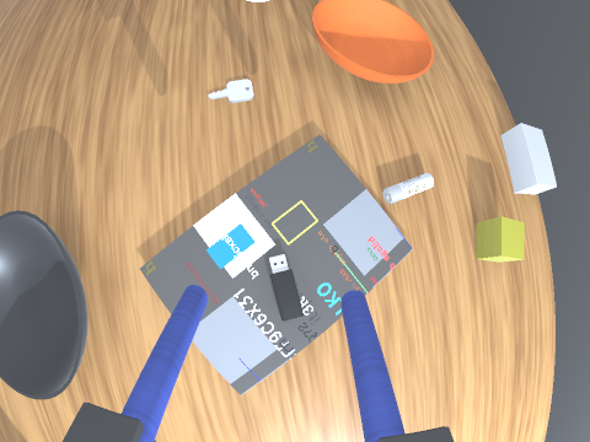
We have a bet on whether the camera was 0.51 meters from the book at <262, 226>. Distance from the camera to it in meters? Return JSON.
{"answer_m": 0.215}

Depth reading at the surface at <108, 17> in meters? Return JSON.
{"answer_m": 0.247}

